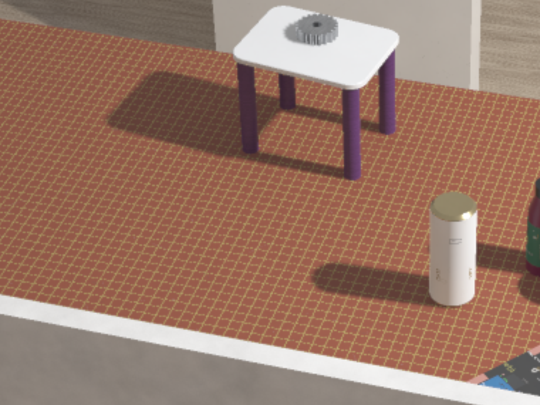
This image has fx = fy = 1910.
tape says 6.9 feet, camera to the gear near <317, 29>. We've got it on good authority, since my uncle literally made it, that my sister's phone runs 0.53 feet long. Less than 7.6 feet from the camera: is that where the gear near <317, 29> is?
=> Yes.
